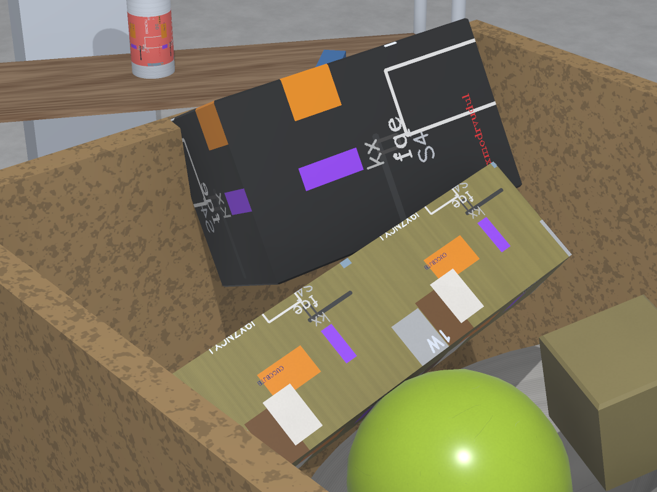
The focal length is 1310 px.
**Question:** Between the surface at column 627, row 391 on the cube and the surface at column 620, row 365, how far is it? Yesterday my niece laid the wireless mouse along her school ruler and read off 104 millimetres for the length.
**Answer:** about 13 millimetres

